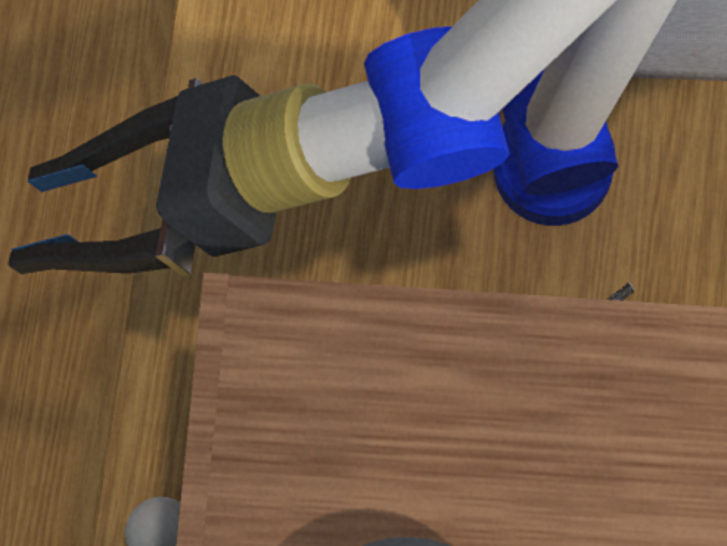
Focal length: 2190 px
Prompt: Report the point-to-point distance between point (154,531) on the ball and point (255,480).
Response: About 0.249 metres apart.

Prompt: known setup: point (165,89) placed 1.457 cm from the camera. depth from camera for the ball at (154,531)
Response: Roughly 1.351 metres.

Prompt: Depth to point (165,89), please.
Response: That 1.457 cm doesn't fit this picture. I'd estimate 1.457 metres.

